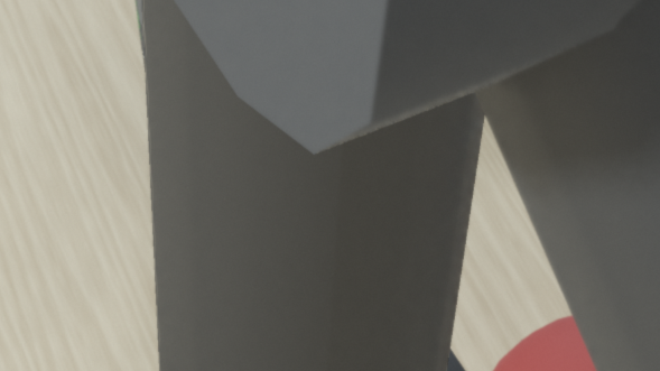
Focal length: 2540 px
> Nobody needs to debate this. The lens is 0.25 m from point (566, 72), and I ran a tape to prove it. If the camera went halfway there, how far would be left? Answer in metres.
0.125 m.
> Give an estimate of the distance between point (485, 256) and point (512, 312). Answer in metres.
0.032 m.
